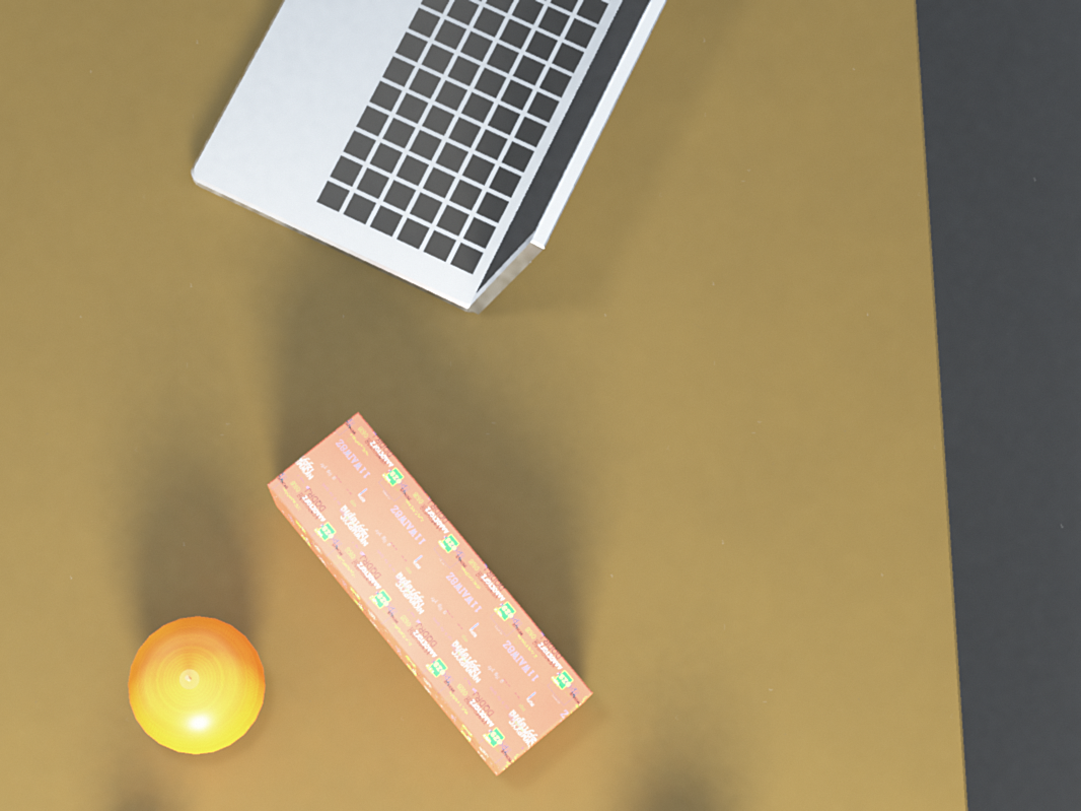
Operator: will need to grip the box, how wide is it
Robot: Probably around 7.2 centimeters.
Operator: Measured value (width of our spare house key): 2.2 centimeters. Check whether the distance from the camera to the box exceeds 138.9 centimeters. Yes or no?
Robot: no
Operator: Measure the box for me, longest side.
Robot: Roughly 21.4 centimeters at its longest.
